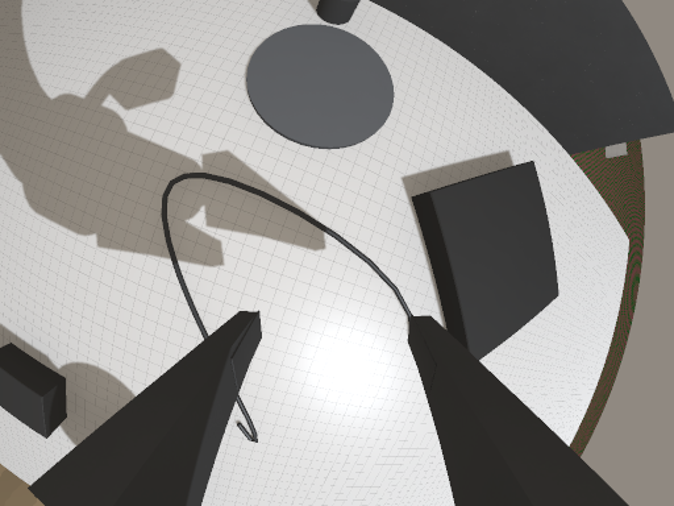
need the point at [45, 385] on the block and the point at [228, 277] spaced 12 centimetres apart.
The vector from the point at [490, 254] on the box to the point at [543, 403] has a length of 24.6 centimetres.
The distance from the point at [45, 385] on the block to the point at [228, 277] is 15.7 centimetres.
